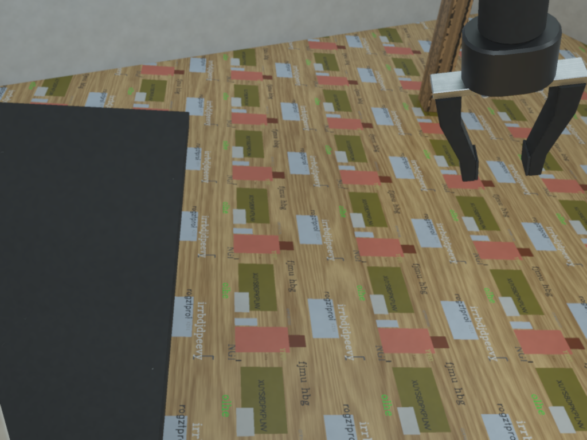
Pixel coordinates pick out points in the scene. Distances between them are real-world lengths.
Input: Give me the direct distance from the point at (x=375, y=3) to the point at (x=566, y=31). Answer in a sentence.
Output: The distance from the point at (x=375, y=3) to the point at (x=566, y=31) is 1060 mm.
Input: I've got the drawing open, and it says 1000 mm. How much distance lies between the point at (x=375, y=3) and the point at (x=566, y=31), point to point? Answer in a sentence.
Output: The Euclidean distance from the point at (x=375, y=3) to the point at (x=566, y=31) measures 1000 mm.
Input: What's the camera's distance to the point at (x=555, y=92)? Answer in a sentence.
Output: The camera is separated from the point at (x=555, y=92) by 418 mm.
